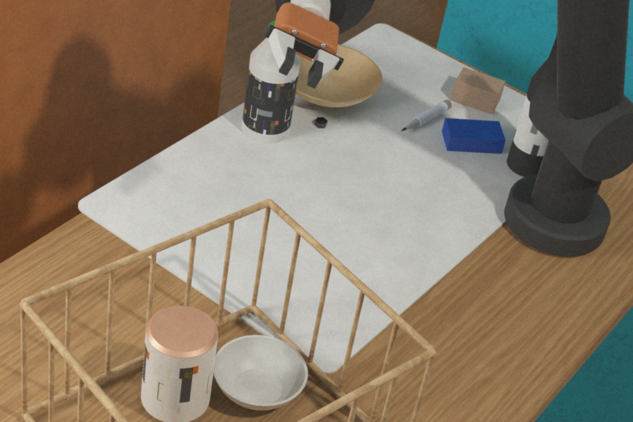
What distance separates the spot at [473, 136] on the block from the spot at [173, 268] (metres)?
0.5 meters
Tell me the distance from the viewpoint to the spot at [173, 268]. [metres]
1.52 meters
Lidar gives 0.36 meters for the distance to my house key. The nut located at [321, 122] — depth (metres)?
1.78 meters
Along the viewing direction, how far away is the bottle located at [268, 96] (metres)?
1.69 meters
